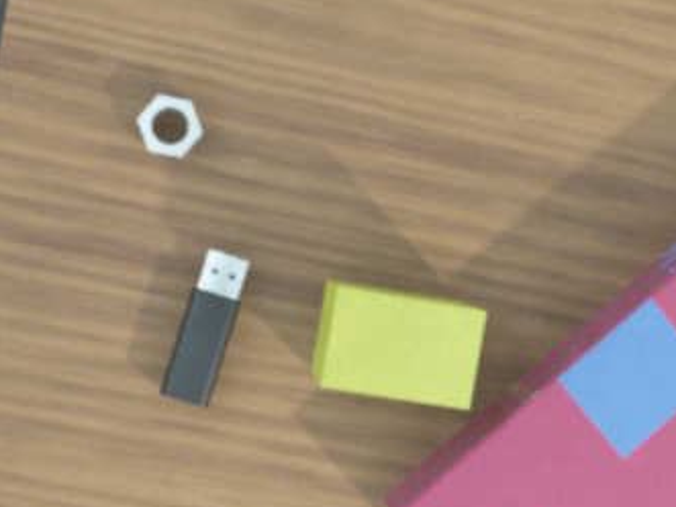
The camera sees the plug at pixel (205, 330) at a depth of 38 centimetres.
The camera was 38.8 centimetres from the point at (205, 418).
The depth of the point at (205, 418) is 38.8 centimetres.
